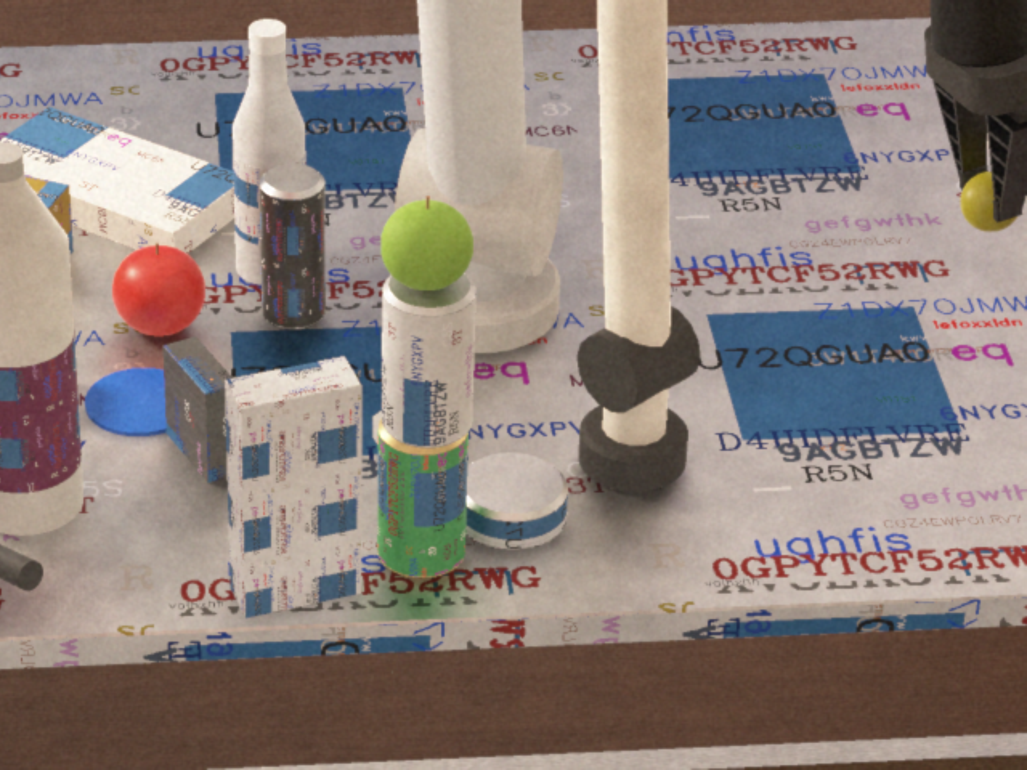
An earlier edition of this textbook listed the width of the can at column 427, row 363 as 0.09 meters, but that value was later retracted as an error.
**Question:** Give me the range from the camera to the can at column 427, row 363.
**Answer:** about 2.25 meters

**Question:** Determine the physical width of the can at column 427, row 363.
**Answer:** about 0.06 meters

